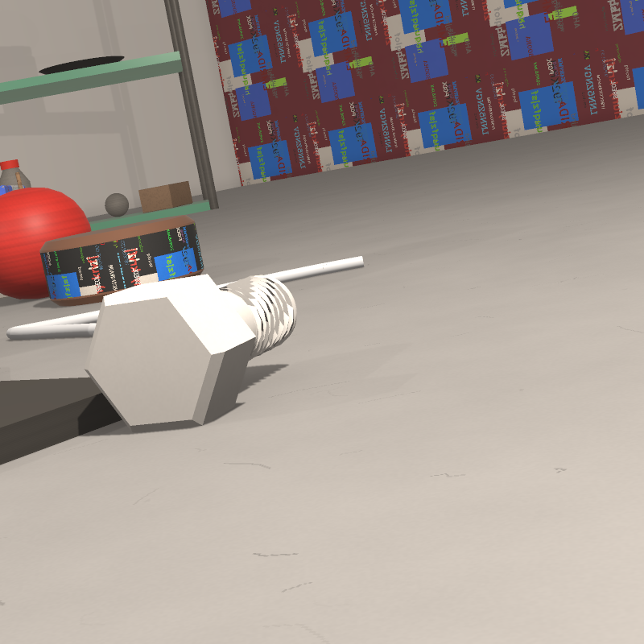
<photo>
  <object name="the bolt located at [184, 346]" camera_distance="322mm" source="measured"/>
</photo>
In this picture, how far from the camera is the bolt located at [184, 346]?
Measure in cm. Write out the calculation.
Distance from the camera = 32.2 cm (your figure)
No estimate is needed, so the answer is 32.2 cm.
